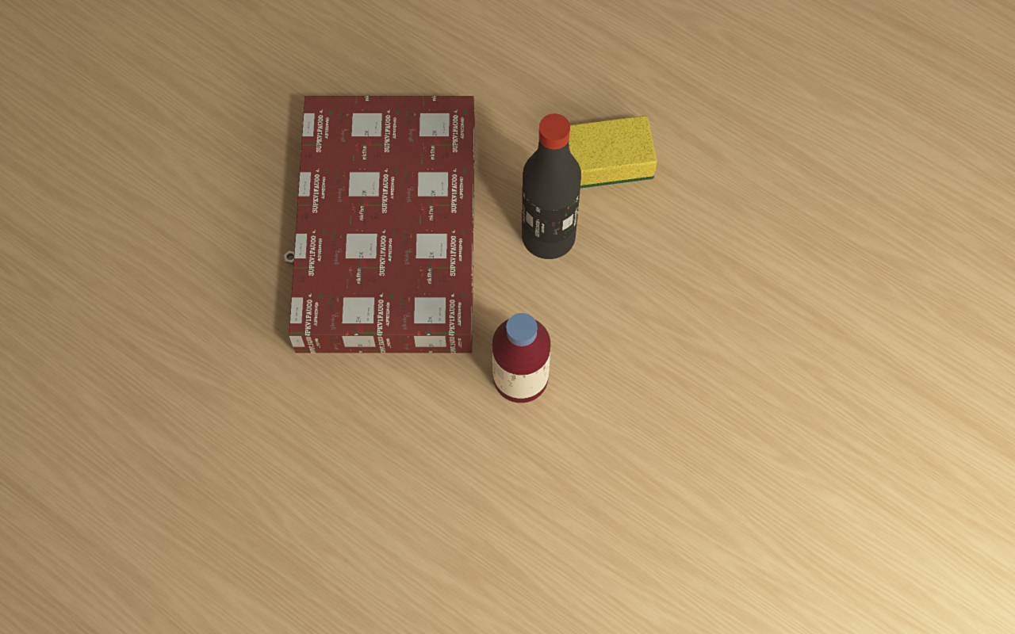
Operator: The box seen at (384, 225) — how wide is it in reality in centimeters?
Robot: About 19 cm.
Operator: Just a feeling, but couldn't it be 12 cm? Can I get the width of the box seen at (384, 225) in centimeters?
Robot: About 19 cm.
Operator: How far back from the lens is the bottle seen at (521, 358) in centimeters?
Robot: About 143 cm.
